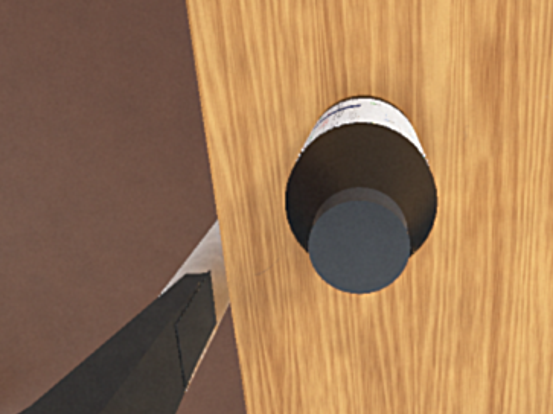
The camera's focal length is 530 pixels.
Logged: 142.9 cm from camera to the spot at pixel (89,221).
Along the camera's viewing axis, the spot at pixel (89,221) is 142.9 cm out.
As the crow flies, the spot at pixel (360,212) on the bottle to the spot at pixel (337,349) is 25.4 cm.
